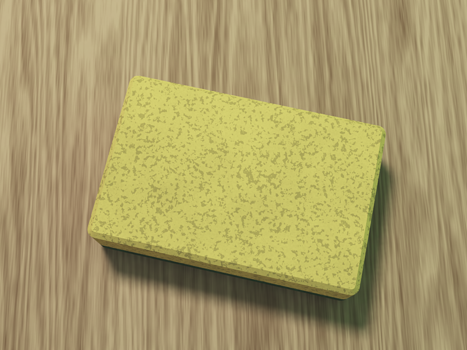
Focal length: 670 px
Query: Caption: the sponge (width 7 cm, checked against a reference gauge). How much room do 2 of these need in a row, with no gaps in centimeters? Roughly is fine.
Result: 14 cm
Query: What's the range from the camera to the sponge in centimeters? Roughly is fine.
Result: 25 cm
